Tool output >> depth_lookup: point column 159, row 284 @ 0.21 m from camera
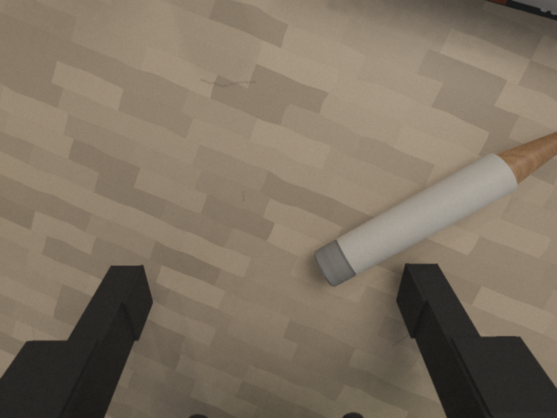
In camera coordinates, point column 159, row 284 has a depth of 0.21 m.
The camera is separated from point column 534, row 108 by 0.174 m.
